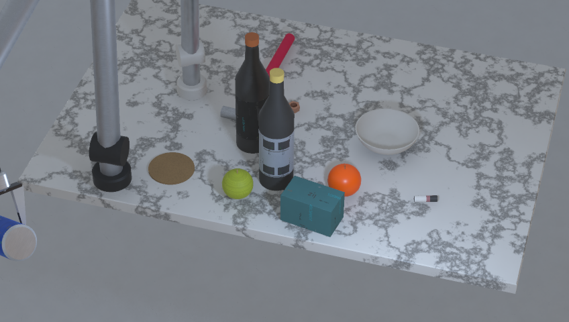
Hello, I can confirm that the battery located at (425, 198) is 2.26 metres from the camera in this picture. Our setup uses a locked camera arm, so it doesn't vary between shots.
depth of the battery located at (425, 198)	2.26 metres
